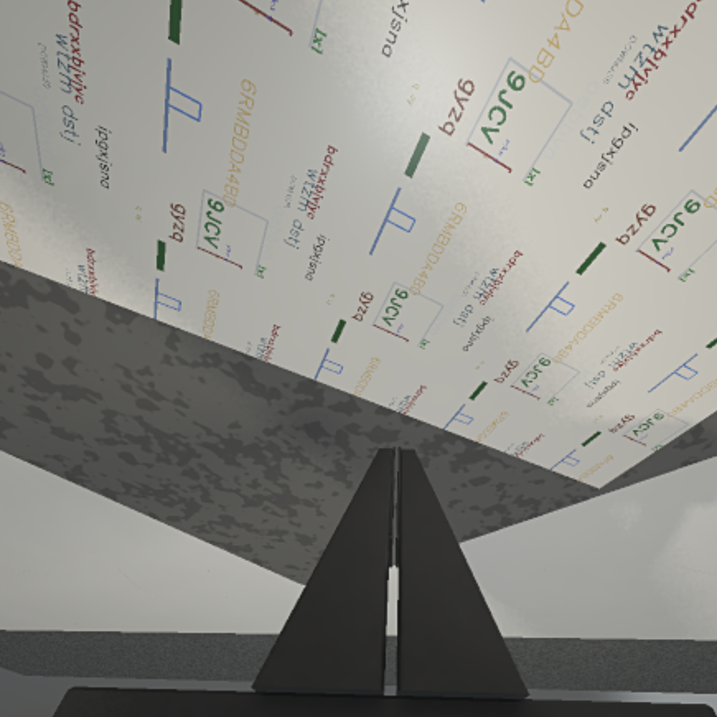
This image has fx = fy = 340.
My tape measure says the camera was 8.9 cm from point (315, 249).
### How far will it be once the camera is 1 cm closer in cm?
7.9 cm

